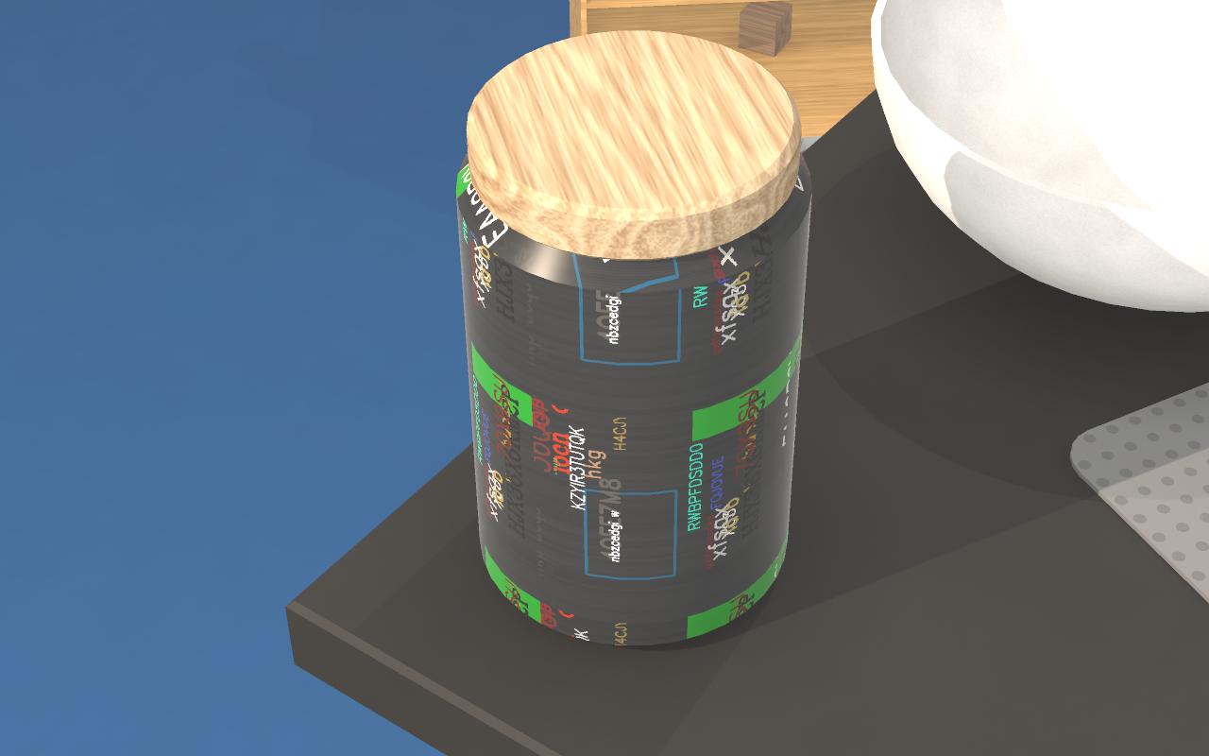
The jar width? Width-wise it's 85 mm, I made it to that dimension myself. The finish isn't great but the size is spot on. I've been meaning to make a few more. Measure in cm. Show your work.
Real size ~ 8.5 cm, as given
No estimate is needed, so the answer is 8.5 cm.
